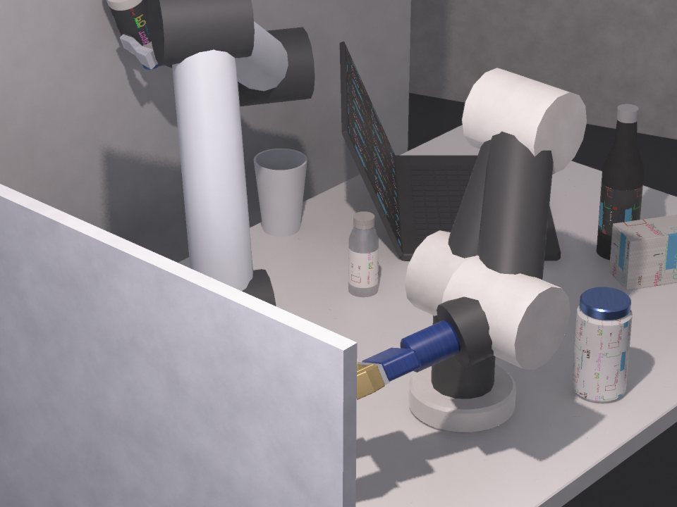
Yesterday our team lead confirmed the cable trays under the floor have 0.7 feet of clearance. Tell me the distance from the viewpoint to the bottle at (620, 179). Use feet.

9.1 feet.

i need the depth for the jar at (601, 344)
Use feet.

8 feet.

